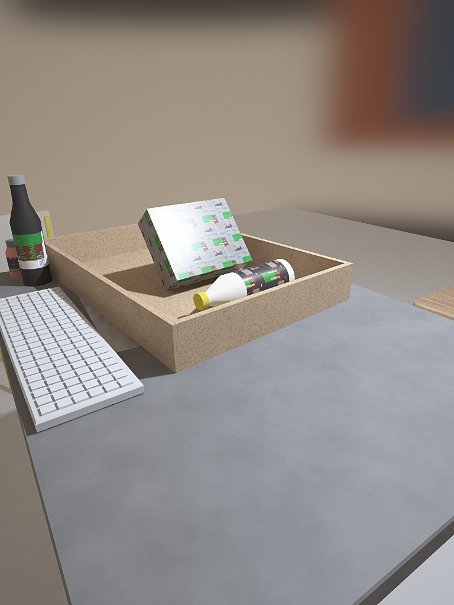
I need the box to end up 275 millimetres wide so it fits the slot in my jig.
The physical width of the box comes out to 209 millimetres.
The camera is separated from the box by 841 millimetres.
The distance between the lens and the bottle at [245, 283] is 724 millimetres.
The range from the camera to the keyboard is 573 millimetres.
